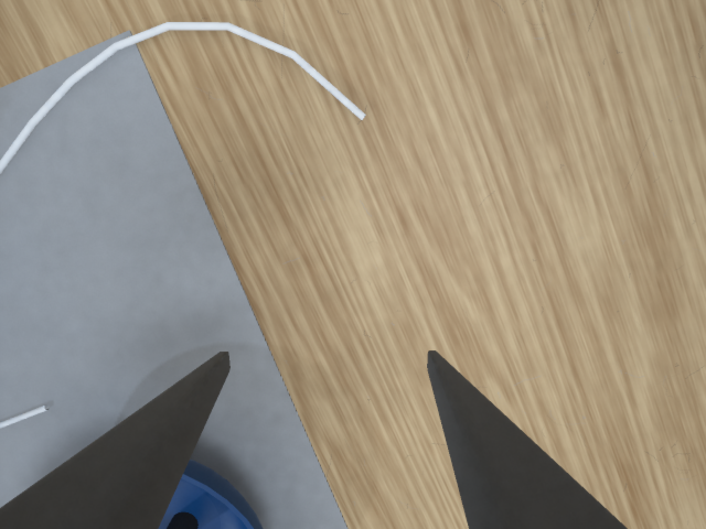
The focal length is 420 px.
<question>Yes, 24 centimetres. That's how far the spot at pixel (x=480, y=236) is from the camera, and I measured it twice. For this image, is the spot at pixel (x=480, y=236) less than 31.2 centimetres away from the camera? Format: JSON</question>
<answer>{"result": true}</answer>
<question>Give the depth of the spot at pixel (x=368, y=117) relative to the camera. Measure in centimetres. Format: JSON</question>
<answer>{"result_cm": 22.9}</answer>
